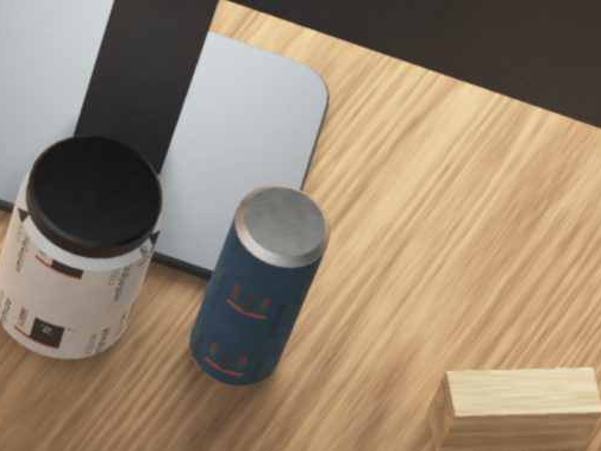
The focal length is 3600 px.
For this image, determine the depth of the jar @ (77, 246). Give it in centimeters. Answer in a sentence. It's 194 cm away.
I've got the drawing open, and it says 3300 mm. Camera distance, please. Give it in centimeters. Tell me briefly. From what you told me, 330 cm.
